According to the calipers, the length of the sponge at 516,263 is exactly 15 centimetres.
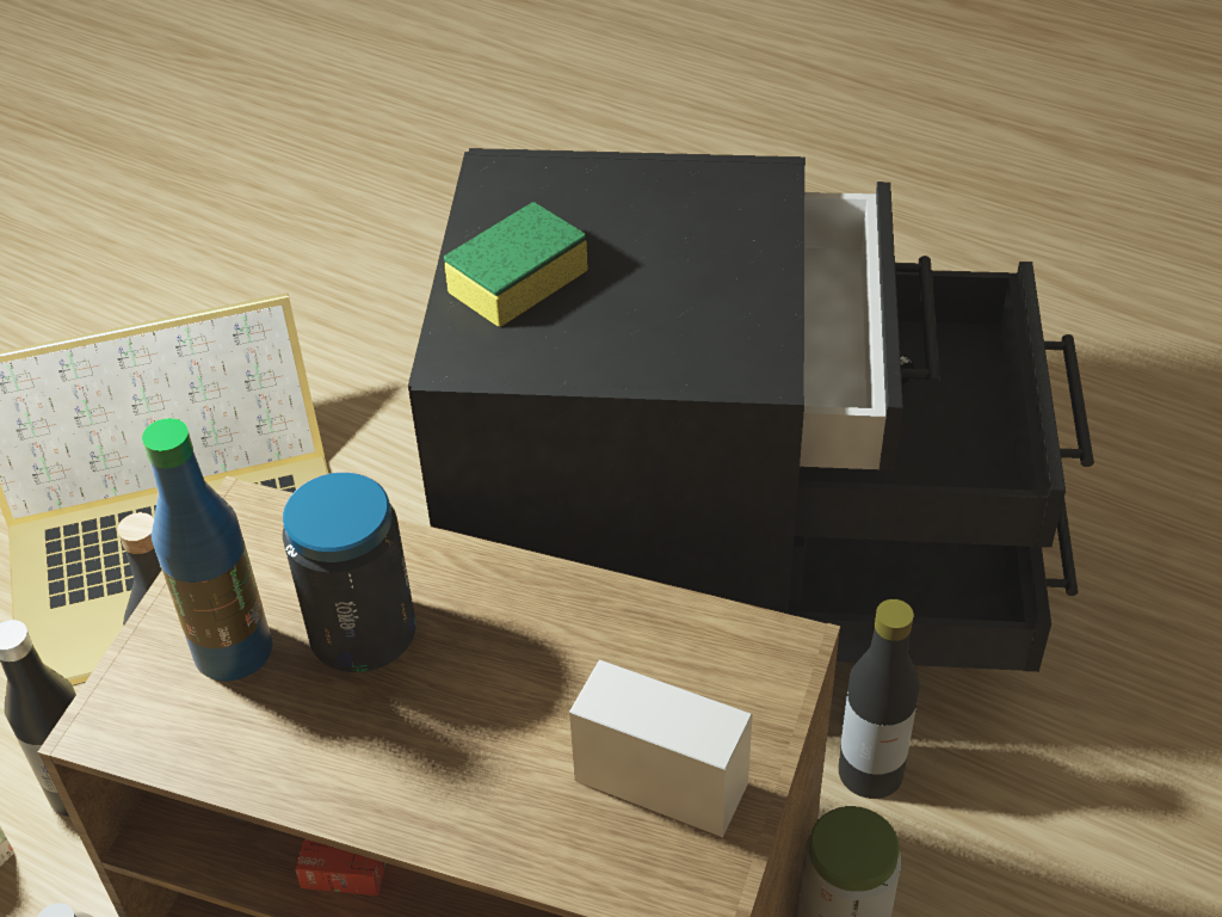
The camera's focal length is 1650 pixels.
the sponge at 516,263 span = 15 centimetres
